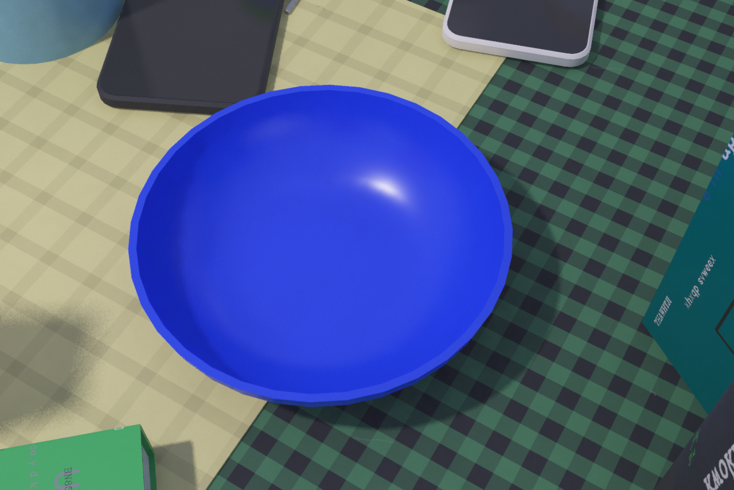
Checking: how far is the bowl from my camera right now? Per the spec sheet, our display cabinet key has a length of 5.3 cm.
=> 38.9 cm from the camera.
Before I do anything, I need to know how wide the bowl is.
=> 14.2 cm
